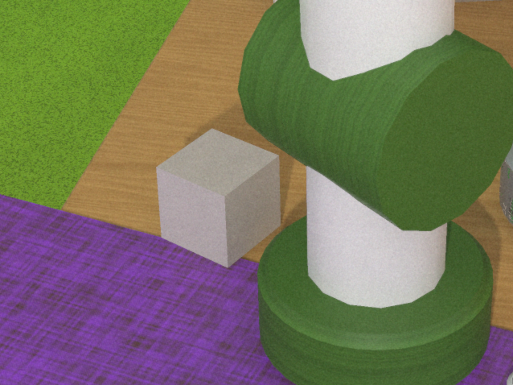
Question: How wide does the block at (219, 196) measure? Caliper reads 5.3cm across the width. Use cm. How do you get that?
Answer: Actual span: about 5.3 cm (given)
No estimate is needed, so the answer is 5.3 cm.
